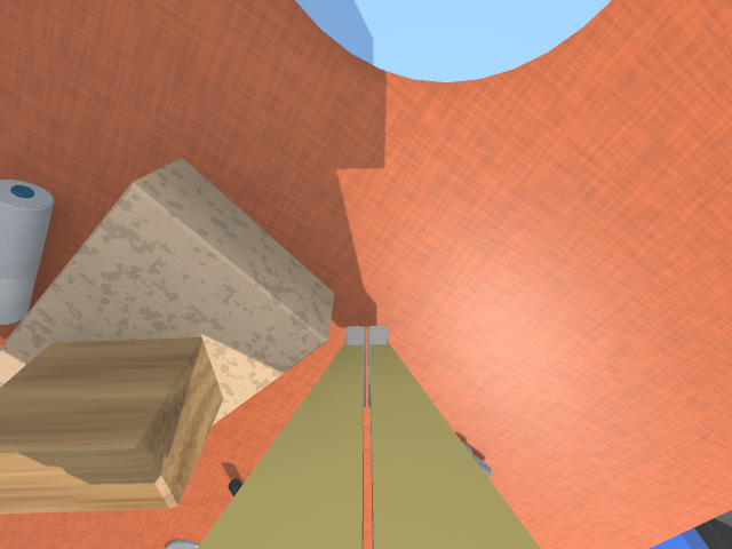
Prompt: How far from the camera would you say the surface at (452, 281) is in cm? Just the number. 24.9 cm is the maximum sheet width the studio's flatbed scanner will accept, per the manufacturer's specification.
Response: 12.8

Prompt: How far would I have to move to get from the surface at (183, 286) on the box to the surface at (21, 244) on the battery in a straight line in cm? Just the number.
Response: 5.6

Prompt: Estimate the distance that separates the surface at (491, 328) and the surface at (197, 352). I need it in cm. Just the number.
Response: 10.5

